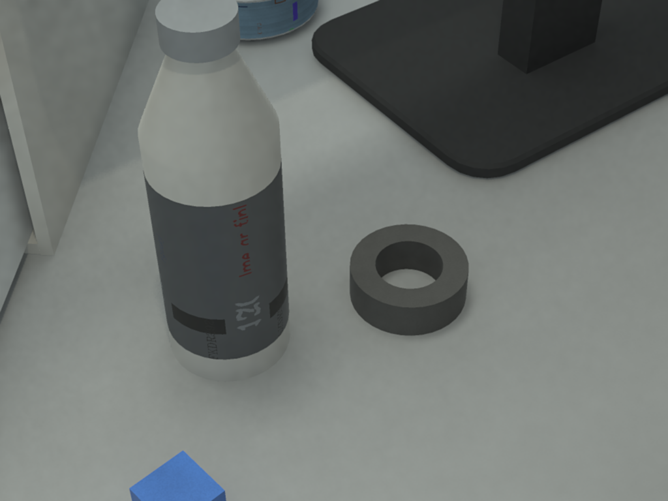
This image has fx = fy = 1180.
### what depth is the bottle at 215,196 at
roughly 45.2 cm

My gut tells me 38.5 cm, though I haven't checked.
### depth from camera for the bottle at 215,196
roughly 45.2 cm

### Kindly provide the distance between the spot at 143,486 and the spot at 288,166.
roughly 23.1 cm

